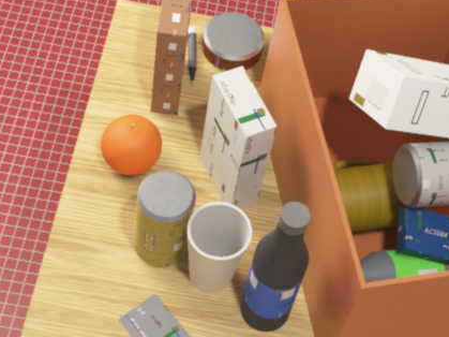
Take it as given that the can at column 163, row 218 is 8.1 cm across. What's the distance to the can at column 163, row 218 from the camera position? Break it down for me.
Real span = 8.1 cm (given)
Opposite edges: (136, 216), (187, 221)
Apparent span = sqrt((187 - 136)^2 + (221 - 216)^2) = 51 px
Focal length ≈ 1030 px
Depth = focal length * real span / apparent span = 1030 * 8.1 / 51 = 163.6 cm
